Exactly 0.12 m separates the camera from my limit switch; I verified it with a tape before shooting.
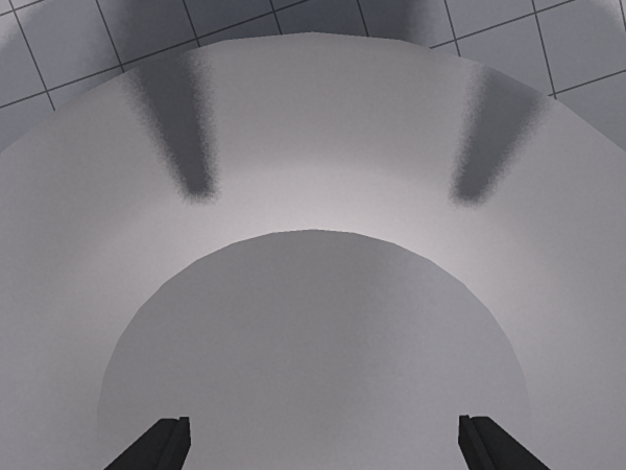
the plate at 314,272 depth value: 0.143 m.
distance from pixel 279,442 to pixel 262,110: 0.094 m.
